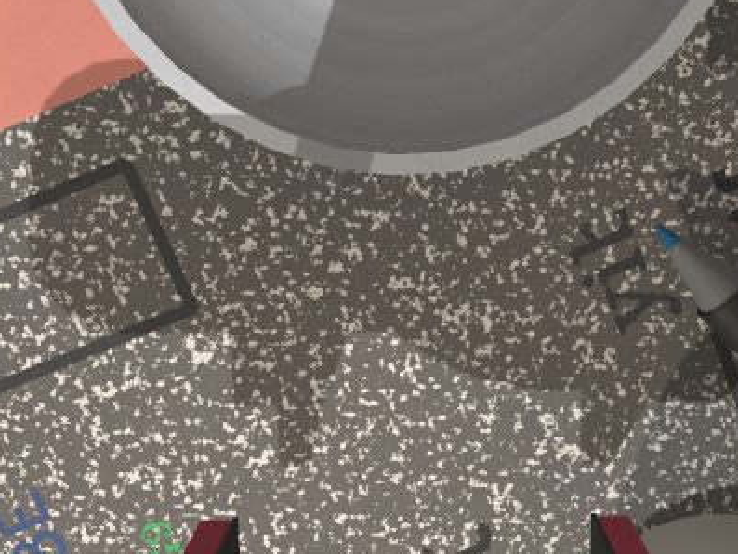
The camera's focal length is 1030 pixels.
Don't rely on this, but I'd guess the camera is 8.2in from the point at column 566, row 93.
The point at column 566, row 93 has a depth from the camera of 6in.
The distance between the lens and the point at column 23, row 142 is 7.2in.
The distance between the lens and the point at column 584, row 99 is 5.8in.
